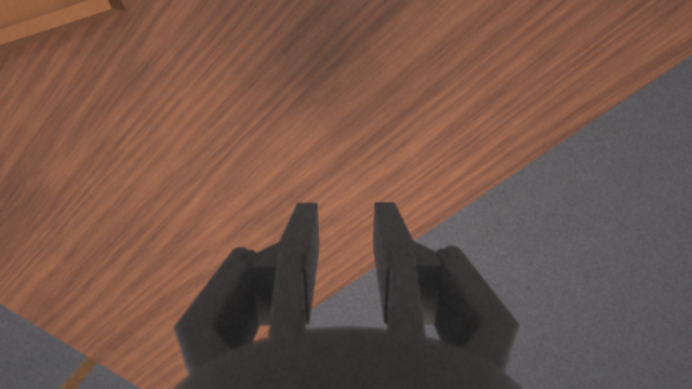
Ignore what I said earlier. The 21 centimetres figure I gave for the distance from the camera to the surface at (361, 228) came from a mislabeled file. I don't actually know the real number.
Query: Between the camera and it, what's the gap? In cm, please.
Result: About 27.1 centimetres from the camera.
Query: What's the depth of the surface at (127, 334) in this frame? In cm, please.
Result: It's 33.1 centimetres away.
